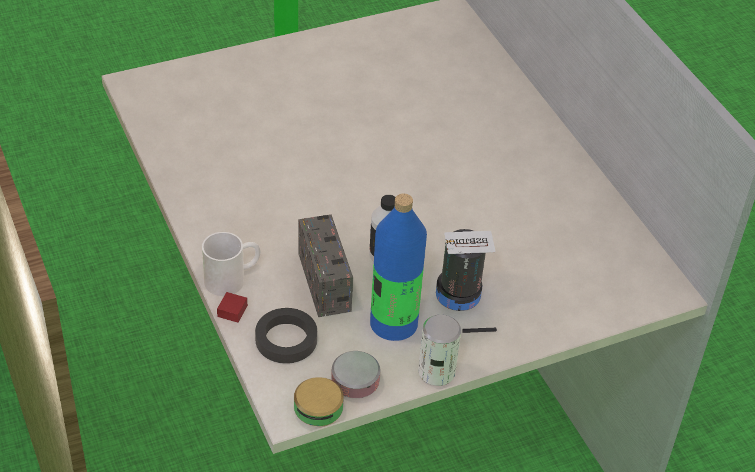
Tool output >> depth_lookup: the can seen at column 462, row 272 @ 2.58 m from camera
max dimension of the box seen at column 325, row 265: 0.2 m.
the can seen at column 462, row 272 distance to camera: 2.58 m.
